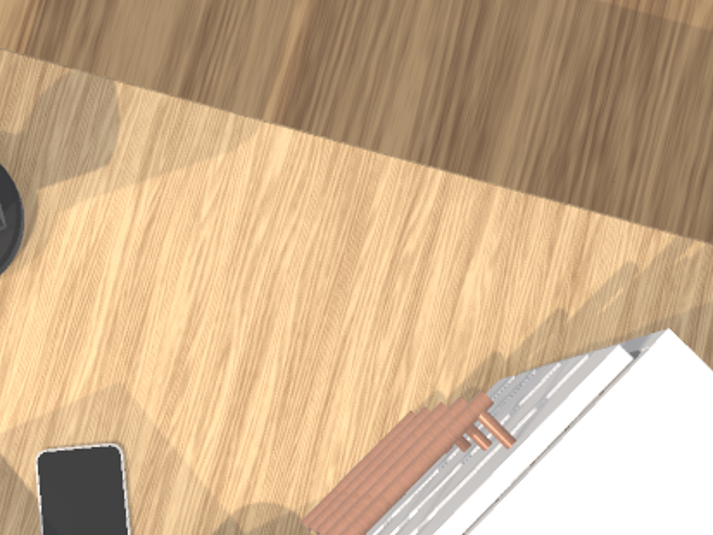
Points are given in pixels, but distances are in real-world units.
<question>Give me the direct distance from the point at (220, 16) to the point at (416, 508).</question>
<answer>1131 millimeters</answer>
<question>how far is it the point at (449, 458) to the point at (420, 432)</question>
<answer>66 millimeters</answer>
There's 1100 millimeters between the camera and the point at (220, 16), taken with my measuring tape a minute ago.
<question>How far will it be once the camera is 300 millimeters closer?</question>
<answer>800 millimeters</answer>
